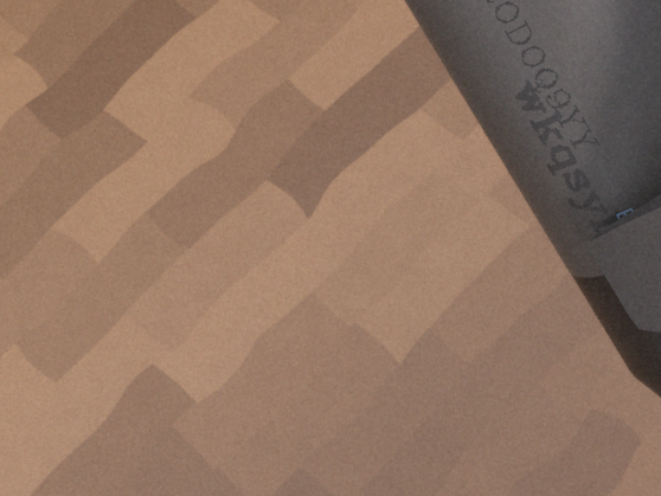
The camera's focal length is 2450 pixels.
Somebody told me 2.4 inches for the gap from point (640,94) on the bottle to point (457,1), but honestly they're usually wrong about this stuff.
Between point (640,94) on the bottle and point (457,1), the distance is 1.4 inches.
